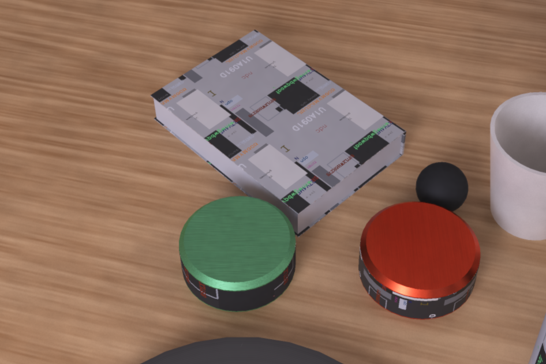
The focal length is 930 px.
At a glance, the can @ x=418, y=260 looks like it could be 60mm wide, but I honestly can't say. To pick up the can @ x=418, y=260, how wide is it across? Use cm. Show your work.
Depth ≈ 65.4 cm
Opposite edges: (359, 248), (477, 272)
Span in pixels = √((477 - 359)² + (272 - 248)²) = 120 px
True span = depth × span in pixels / focal length = 65.4 × 120 / 930 = 8.4 cm
